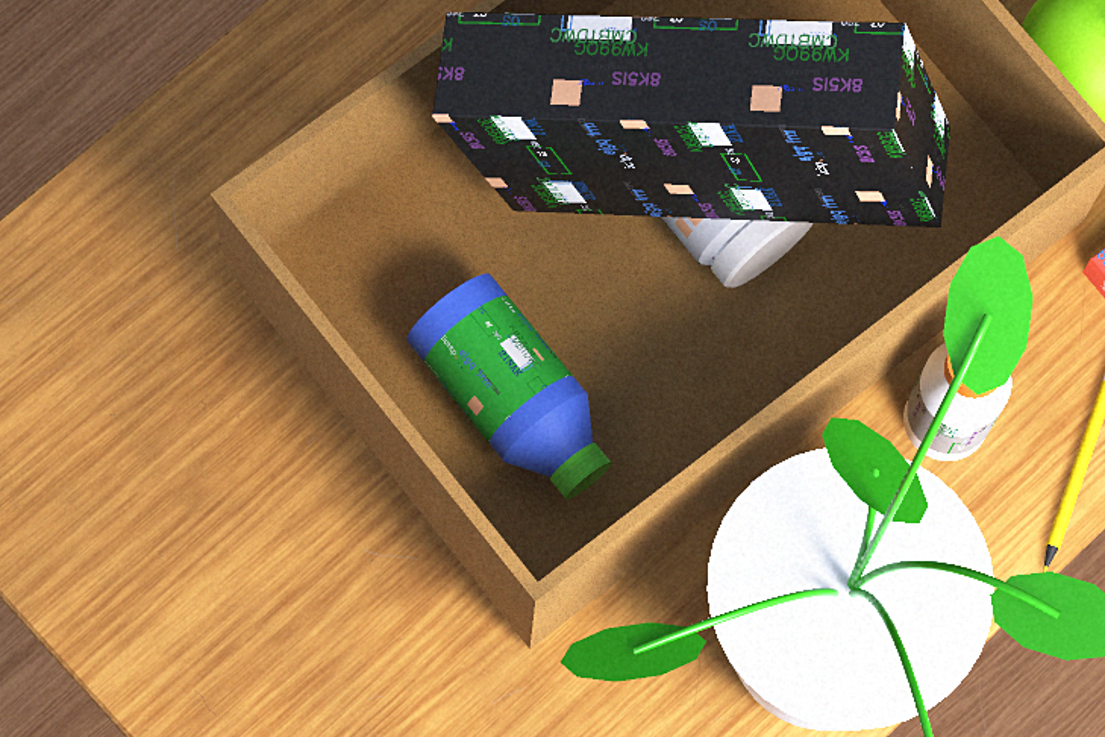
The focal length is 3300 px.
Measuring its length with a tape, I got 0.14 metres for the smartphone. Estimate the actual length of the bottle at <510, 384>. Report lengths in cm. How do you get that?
Depth ≈ 168.4 cm
Edges: (441, 298), (590, 483)
Size in the image = √((590 - 441)² + (483 - 298)²) = 238 px
True size = depth × size in the image / focal length = 168.4 × 238 / 3300 = 12.1 cm
